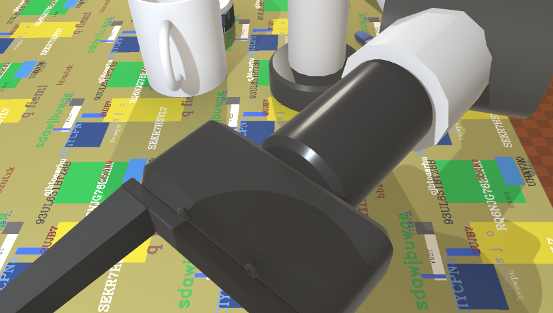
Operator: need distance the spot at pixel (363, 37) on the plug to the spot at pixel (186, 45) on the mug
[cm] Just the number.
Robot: 22.3
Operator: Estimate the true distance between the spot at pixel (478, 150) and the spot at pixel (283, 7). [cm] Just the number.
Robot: 34.2
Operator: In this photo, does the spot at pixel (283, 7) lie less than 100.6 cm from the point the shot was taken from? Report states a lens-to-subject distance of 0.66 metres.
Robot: yes
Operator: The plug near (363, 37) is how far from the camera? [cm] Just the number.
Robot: 58.2
